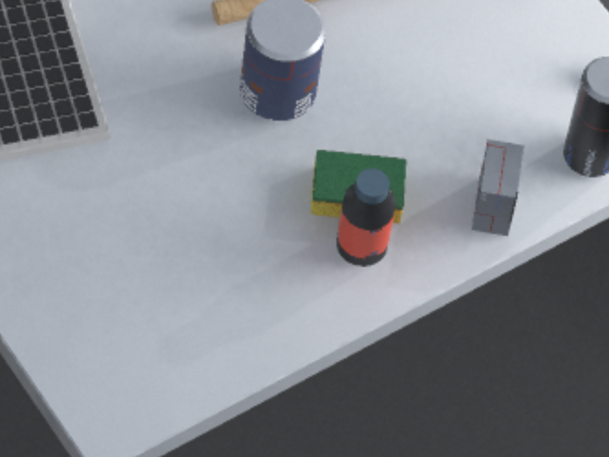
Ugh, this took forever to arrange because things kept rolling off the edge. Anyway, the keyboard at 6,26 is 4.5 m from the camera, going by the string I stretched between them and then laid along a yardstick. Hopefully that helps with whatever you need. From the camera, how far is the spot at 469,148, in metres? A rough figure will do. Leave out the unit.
4.5
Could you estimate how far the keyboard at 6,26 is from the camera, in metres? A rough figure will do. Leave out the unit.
4.5
